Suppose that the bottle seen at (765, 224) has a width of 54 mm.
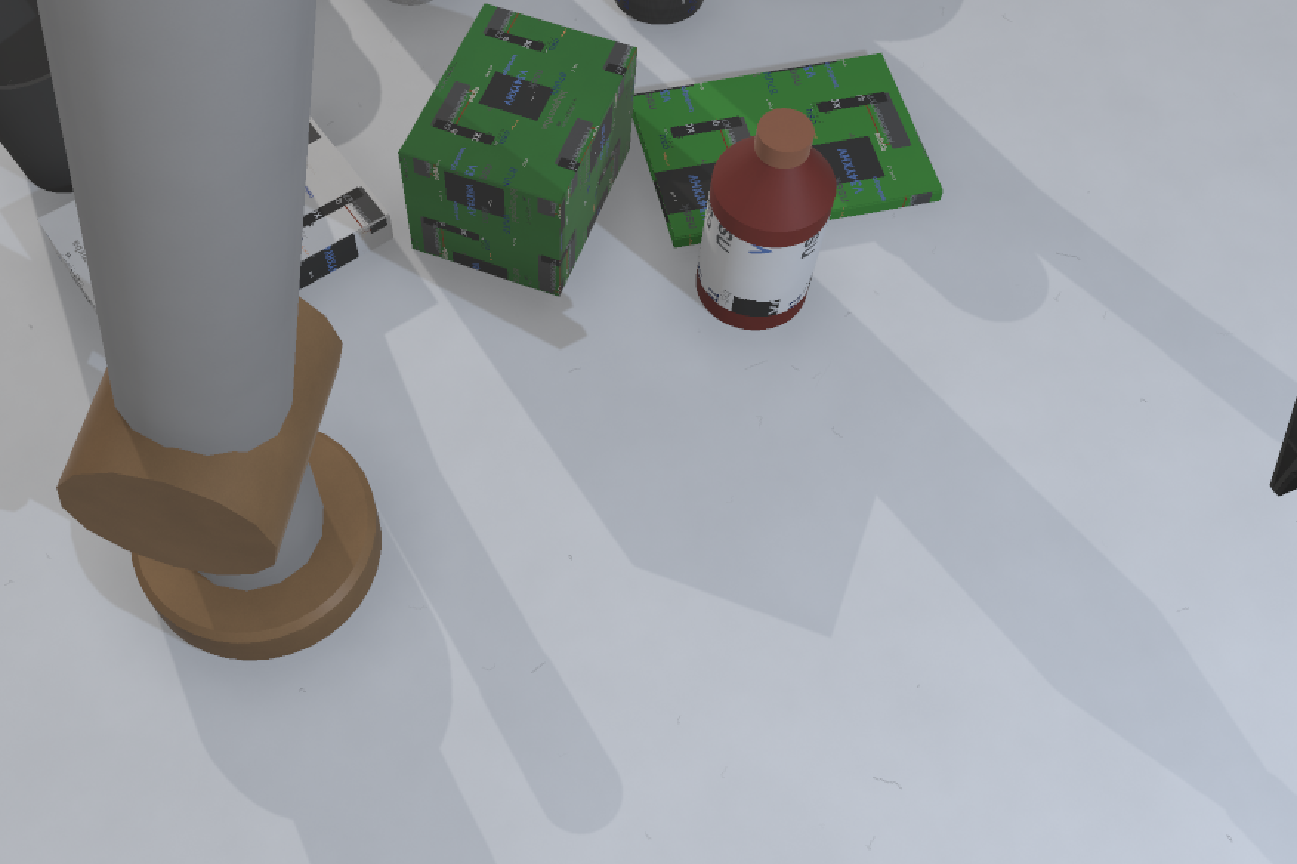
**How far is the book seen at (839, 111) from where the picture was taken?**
737 mm.

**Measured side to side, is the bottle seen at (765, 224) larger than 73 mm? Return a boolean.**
False

